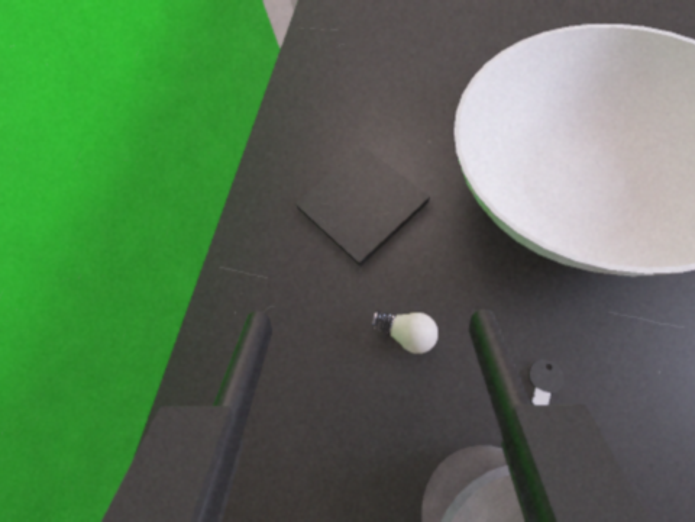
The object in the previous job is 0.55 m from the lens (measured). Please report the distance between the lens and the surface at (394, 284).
0.275 m

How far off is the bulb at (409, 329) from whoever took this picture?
0.235 m

